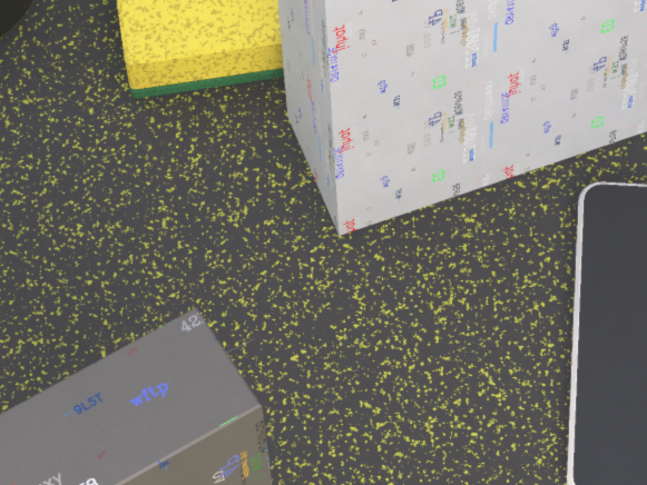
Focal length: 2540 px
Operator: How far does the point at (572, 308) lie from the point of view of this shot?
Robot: 100.9 cm
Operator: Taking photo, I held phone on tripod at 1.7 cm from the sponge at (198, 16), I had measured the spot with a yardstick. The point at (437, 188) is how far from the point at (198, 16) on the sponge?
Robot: 12.4 cm
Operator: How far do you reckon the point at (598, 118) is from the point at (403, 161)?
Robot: 8.6 cm
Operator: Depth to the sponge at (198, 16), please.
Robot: I think there's been a mix-up: it looks like 105 cm, not 1.7 cm.
